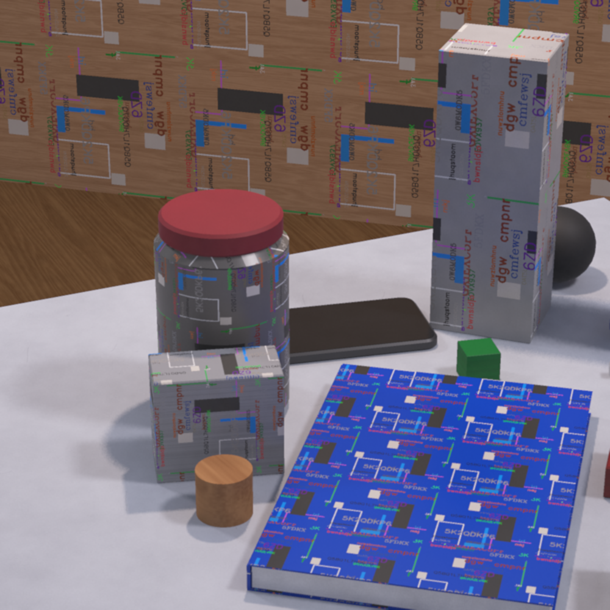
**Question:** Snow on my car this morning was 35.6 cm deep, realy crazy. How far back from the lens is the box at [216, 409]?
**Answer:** Maybe 103.1 cm.

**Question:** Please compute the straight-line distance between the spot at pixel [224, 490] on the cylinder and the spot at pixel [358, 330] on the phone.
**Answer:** Just about 25.2 cm.

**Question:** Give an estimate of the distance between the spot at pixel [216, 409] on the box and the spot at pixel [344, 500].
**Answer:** Straight line: 9.5 cm.

